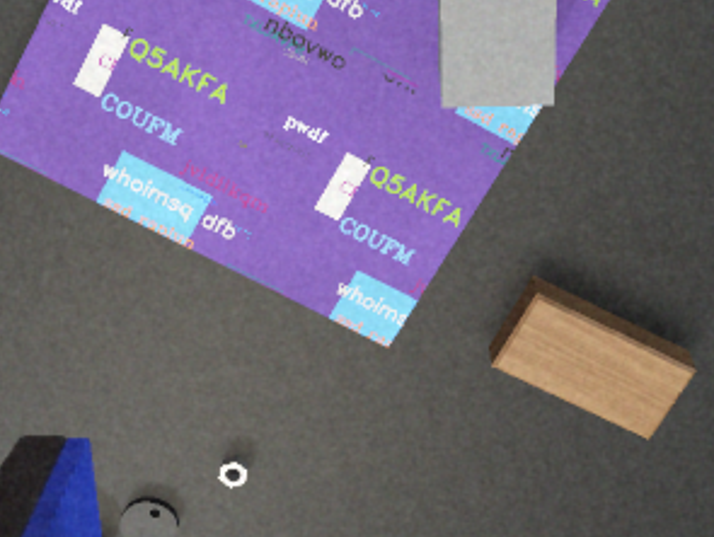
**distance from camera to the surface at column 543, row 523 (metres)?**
0.525m

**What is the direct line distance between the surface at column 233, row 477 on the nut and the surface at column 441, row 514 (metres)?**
0.081m

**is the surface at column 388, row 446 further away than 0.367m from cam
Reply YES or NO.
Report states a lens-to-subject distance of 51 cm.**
YES

